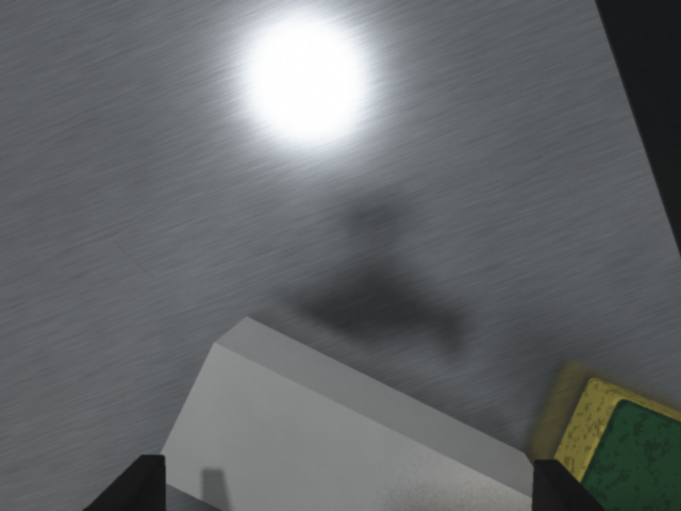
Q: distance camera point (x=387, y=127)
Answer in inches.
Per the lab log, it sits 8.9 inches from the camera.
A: 8.9 inches.
